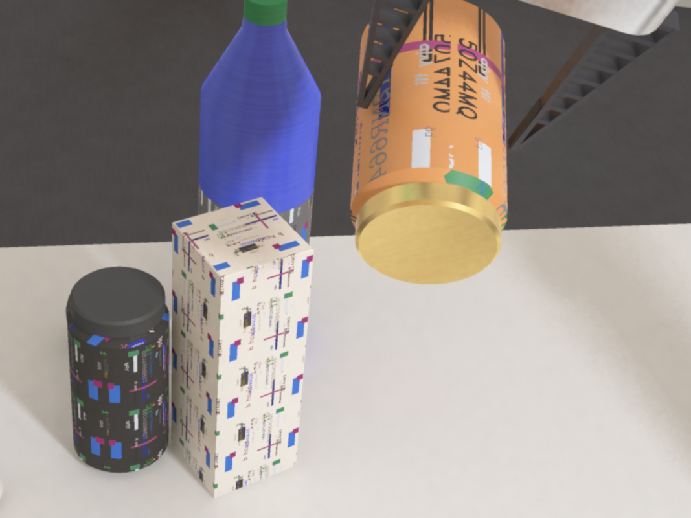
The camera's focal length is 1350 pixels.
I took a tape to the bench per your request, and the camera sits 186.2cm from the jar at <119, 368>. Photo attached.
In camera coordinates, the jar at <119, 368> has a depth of 186.2cm.
